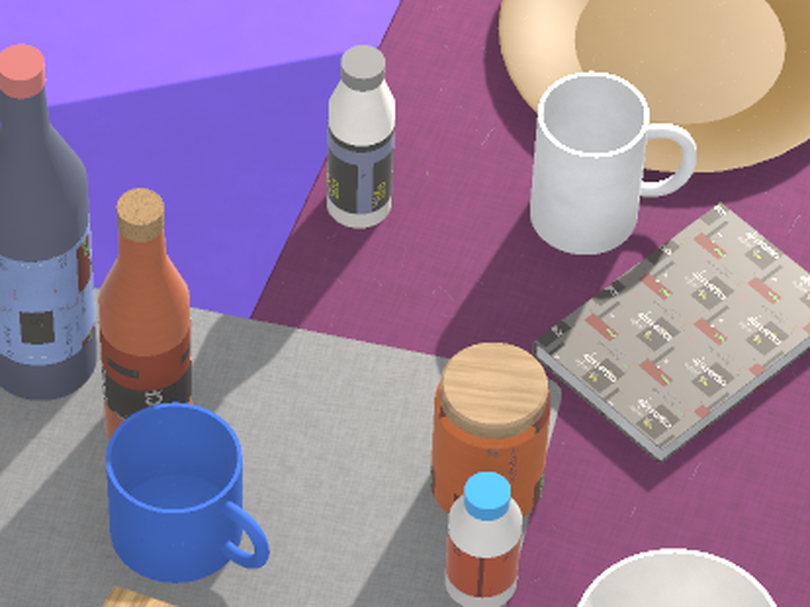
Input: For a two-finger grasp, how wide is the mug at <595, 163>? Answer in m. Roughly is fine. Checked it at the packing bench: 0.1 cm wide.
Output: 0.1 cm can't be right. It looks like about 0.1 m.
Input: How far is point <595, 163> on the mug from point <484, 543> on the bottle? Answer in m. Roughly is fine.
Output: 0.3 m
